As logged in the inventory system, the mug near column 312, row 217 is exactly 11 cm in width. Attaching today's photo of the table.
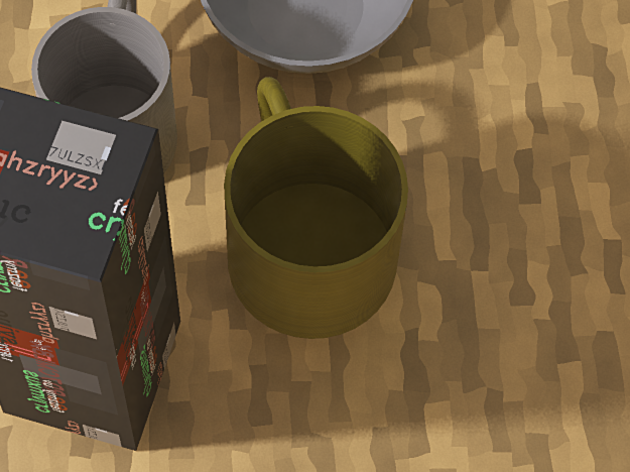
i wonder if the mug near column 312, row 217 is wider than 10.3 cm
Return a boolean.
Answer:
True
